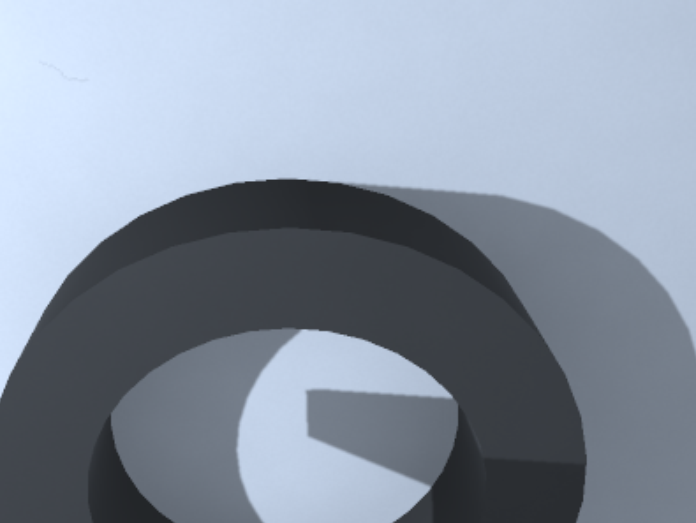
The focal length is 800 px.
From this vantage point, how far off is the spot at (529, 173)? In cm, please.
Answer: Roughly 15cm.
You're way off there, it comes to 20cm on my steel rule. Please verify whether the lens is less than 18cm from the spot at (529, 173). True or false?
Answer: False.
